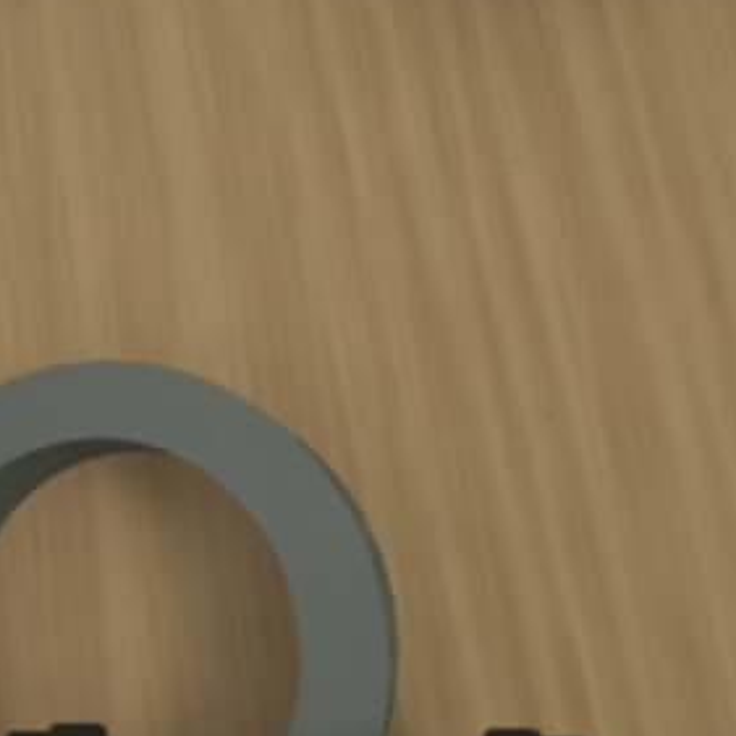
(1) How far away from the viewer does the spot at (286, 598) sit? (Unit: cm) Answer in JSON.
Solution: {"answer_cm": 17.6}
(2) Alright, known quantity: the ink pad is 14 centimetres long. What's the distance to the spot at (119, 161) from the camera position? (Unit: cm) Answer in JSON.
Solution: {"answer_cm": 19.7}
